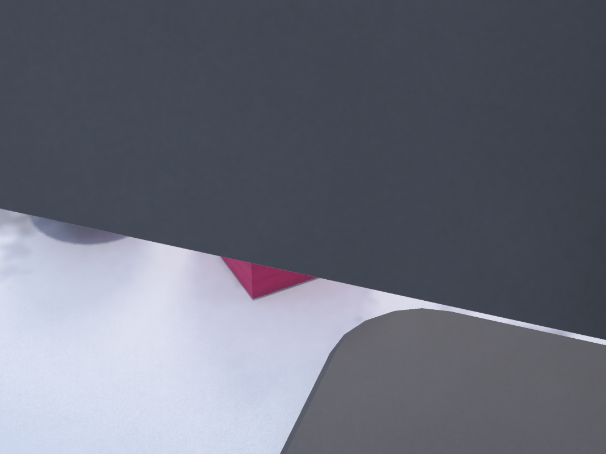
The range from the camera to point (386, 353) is 38.9cm.
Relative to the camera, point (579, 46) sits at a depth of 24.1cm.
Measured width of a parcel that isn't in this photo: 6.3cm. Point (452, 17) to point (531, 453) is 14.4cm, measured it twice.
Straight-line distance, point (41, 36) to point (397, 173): 6.8cm.
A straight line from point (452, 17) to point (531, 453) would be 14.4cm long.
